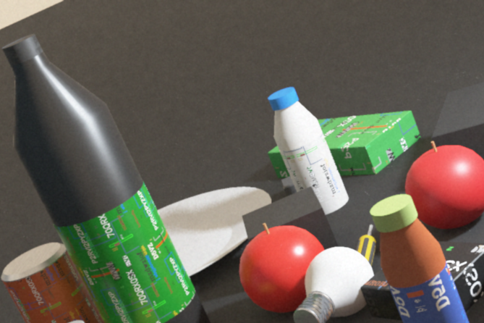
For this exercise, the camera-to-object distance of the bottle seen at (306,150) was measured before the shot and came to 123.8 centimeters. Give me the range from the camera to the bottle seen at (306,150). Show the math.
Depth = 123.8 cm (your figure)
So the depth is 123.8 cm.
